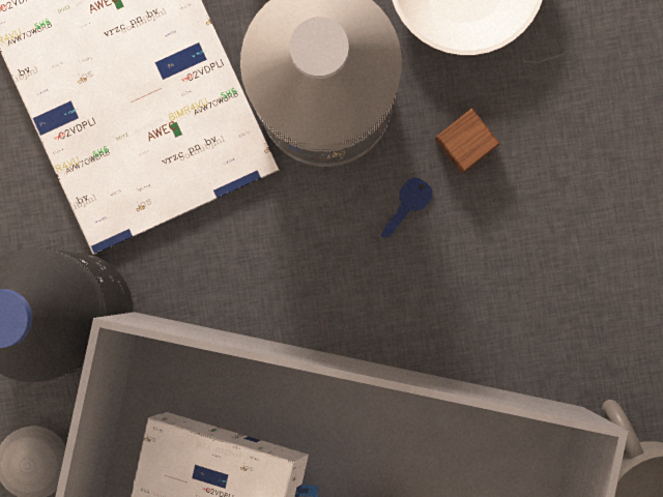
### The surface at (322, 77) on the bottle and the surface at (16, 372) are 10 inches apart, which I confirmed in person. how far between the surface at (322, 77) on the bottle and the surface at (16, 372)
10 inches.

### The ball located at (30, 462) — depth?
51.8 inches.

